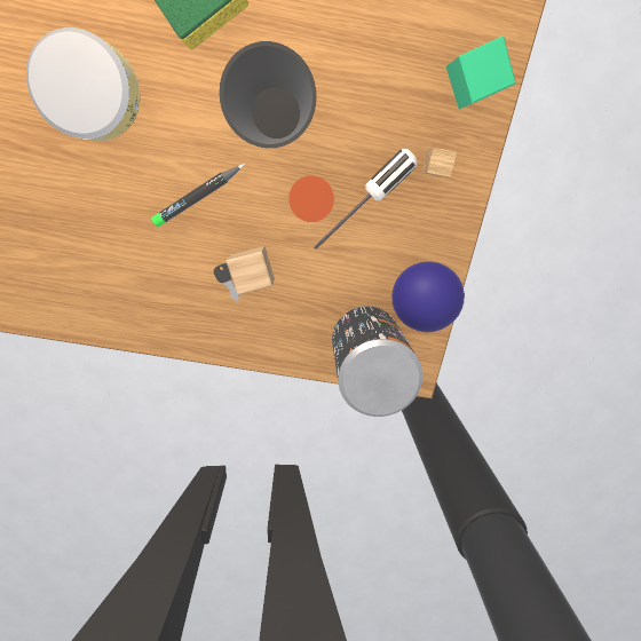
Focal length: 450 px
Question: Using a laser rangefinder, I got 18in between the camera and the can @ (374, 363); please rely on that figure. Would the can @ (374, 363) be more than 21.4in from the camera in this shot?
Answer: no

